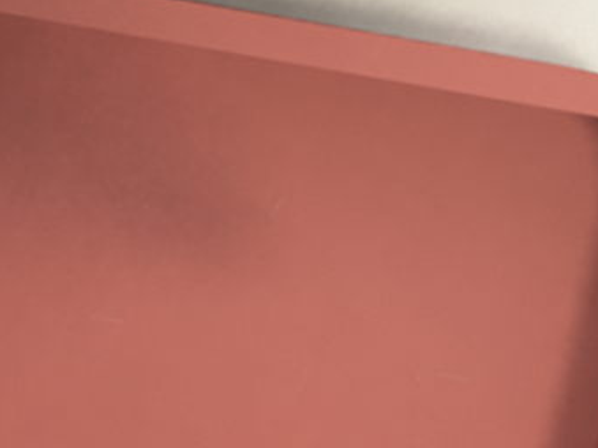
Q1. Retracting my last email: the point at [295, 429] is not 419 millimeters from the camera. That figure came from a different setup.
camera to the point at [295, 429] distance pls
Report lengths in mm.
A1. around 248 millimeters

